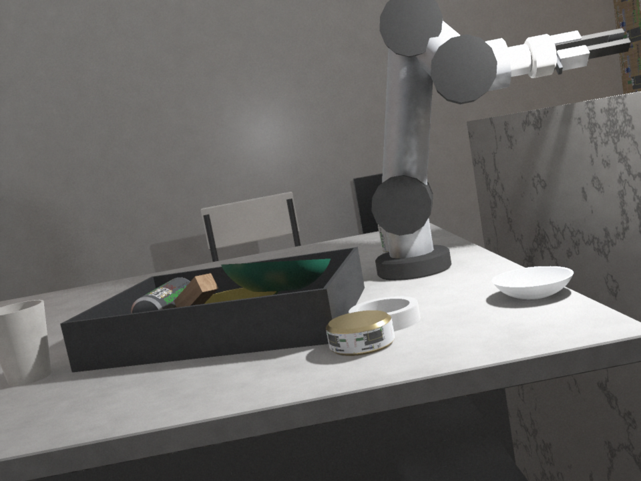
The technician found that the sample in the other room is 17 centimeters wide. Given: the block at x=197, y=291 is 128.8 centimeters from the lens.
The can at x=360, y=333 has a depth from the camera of 107.2 centimeters.
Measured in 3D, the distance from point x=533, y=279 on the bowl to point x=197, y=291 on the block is 67.5 centimeters.
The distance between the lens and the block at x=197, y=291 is 128.8 centimeters.
